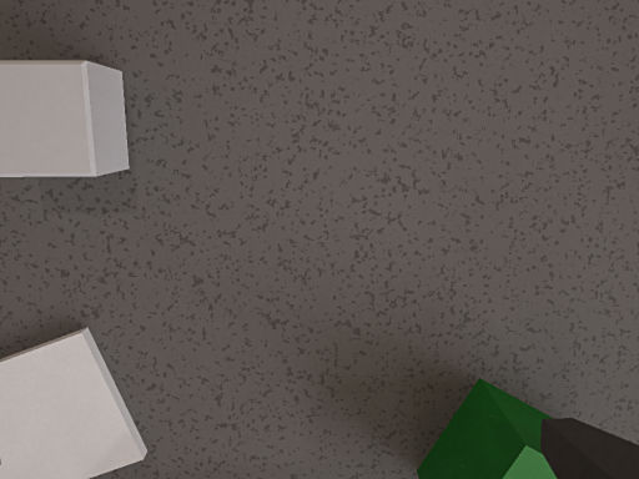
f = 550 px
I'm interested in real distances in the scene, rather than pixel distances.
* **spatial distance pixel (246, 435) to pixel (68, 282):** 0.08m
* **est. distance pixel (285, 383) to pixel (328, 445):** 0.028m
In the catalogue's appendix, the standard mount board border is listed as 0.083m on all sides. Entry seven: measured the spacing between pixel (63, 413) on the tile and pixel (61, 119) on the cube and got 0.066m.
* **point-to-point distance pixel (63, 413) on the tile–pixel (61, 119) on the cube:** 0.066m
